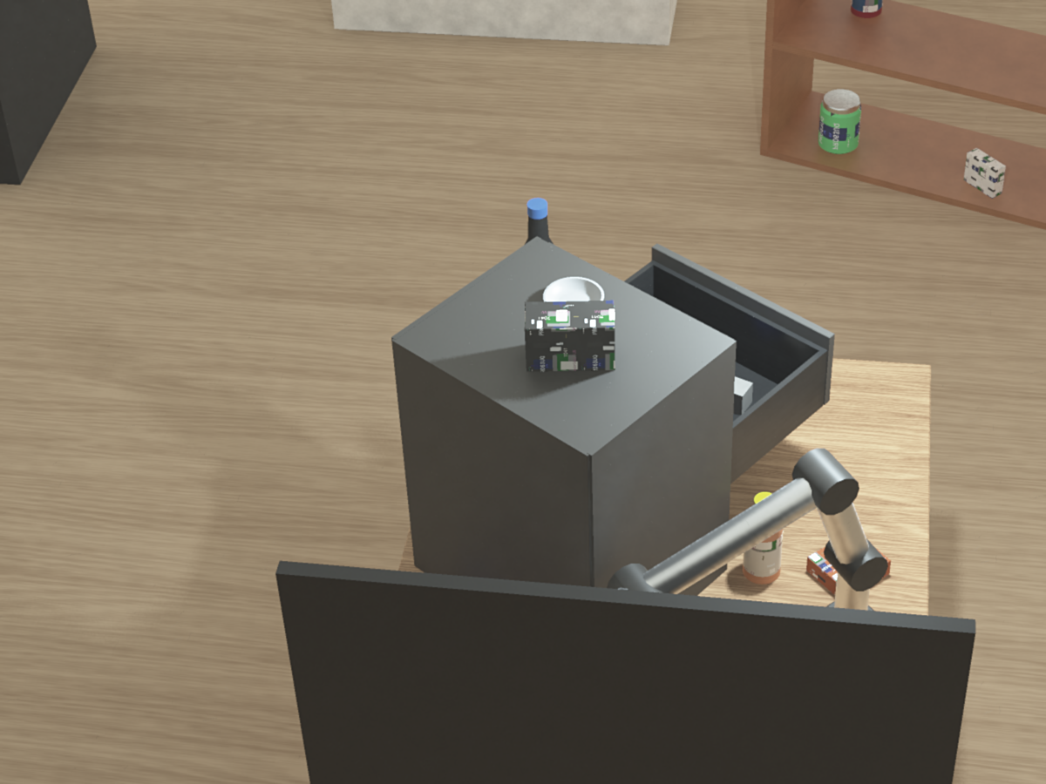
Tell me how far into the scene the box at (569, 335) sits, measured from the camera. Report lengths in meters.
2.63 m

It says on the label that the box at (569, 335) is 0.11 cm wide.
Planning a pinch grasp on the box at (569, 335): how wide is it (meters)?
0.11 cm can't be right. It looks like about 0.11 m.

